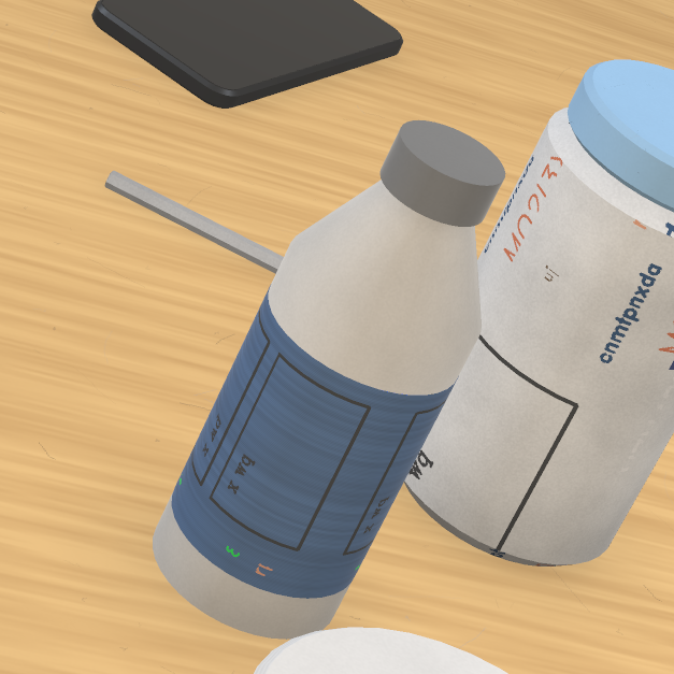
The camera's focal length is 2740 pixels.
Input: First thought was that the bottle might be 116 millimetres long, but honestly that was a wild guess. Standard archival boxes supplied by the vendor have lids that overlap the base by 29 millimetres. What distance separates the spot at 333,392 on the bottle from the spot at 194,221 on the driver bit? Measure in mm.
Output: 225
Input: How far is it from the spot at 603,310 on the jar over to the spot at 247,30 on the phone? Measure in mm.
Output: 321
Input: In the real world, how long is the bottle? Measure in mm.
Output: 149
